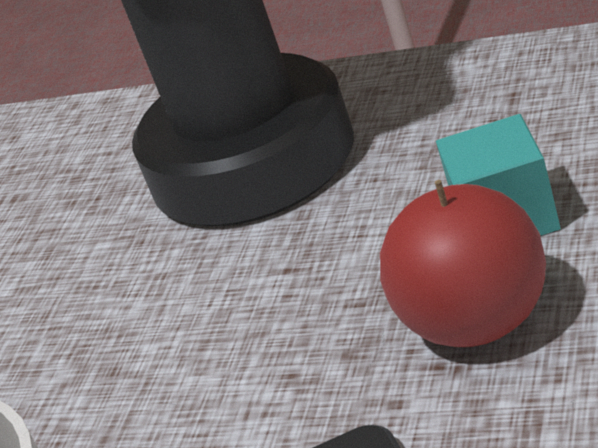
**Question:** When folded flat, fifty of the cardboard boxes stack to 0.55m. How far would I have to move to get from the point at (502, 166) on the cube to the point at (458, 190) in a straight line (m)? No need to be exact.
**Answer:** That's roughly 0.04m.

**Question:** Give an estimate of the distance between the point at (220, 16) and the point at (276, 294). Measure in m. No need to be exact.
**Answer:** About 0.12m, straight-line.

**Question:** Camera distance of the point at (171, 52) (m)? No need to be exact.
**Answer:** 0.61m or so.

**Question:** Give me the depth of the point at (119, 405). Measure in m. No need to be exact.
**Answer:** Close to 0.55m.

